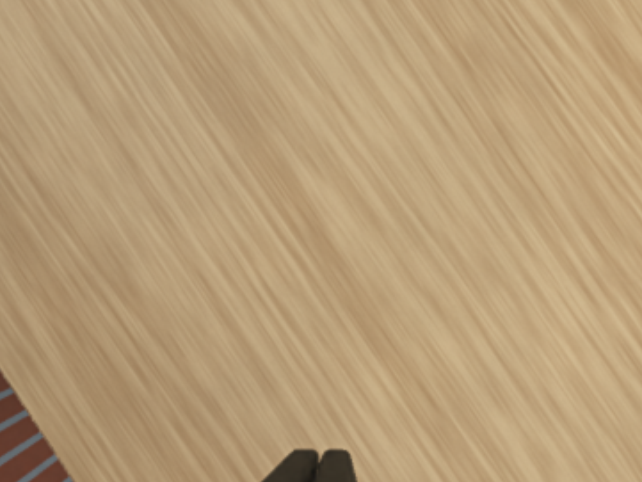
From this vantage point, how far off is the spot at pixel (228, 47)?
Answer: 22 cm
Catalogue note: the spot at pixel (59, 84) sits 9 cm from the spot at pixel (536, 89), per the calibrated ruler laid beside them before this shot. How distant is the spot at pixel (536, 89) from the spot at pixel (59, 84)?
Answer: 9 cm
